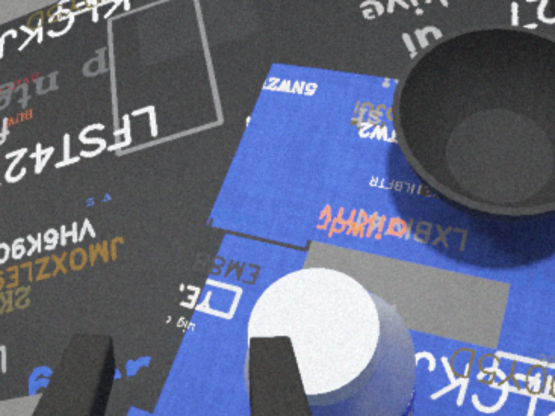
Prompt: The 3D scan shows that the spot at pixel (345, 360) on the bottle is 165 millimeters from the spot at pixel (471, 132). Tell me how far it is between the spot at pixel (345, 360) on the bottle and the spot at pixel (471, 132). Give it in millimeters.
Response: 165

